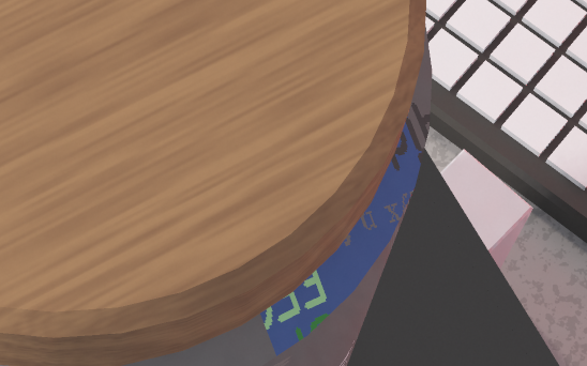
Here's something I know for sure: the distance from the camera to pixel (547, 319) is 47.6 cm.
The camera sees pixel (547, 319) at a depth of 47.6 cm.
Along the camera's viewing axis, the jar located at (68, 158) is 14 cm out.
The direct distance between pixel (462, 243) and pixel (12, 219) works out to 12.2 cm.
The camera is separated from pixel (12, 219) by 13.7 cm.
